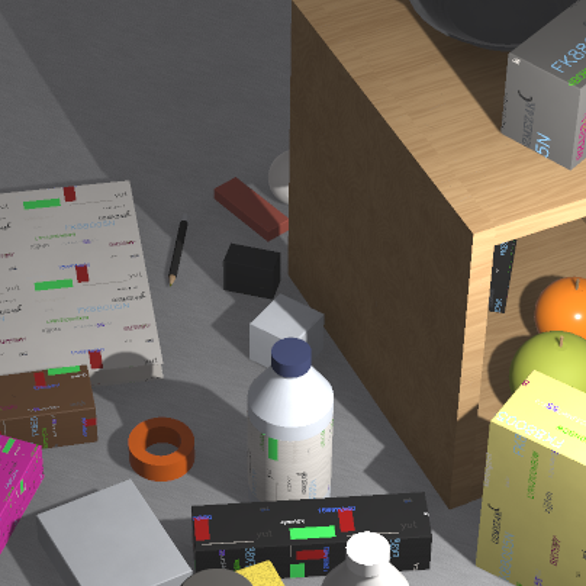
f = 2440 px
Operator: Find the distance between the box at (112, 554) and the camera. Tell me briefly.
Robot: 1.84 meters or so.
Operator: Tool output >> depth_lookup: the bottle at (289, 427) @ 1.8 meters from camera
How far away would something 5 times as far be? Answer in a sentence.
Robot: That would be 9 meters.
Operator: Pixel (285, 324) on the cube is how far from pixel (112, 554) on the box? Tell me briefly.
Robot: 0.27 meters
